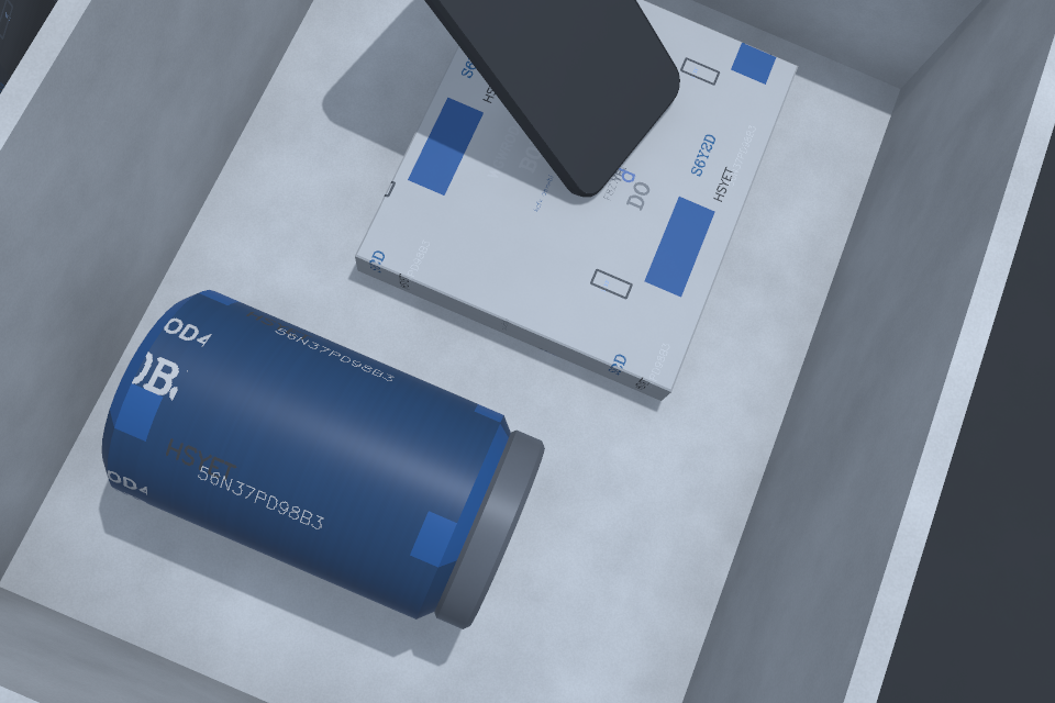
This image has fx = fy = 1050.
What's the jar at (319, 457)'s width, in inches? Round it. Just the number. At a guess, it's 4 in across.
3
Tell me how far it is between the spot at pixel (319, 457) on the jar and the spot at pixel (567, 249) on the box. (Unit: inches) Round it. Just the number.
6
